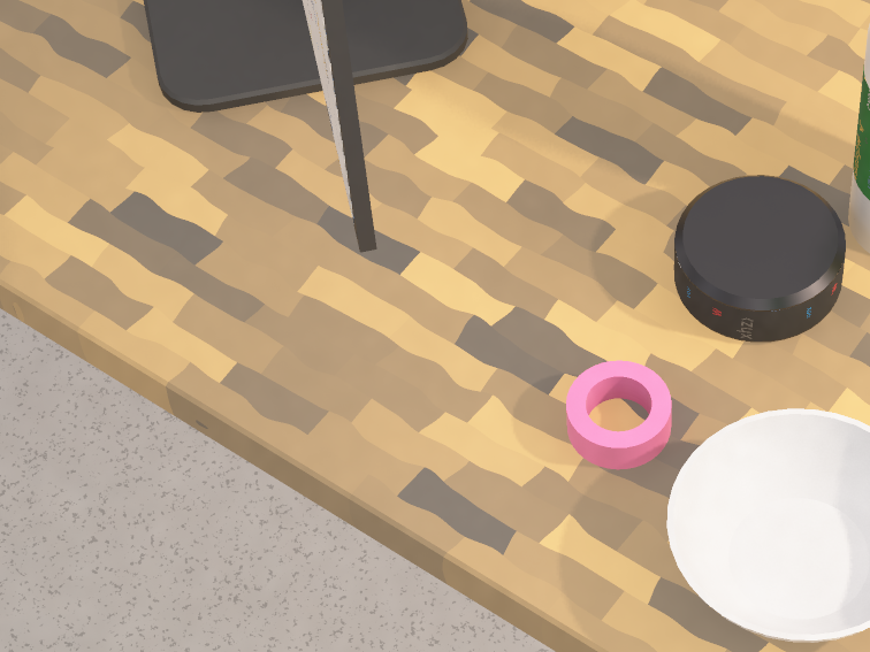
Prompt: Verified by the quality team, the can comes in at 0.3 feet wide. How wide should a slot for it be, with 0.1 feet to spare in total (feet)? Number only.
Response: 0.4

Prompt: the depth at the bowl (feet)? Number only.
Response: 4.4

